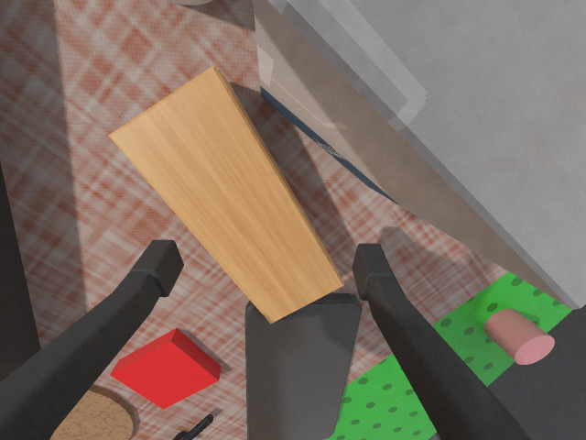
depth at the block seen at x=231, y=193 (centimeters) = 8.6
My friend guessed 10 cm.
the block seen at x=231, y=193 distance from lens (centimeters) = 8.6
